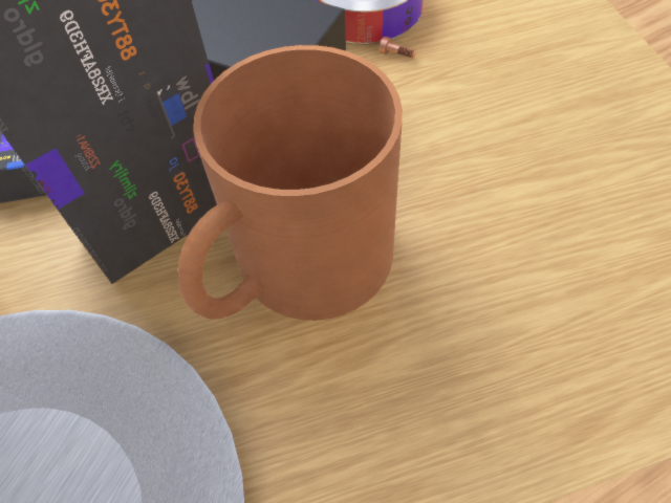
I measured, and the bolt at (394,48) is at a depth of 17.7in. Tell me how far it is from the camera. 17.7in
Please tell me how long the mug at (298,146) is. 5.6in
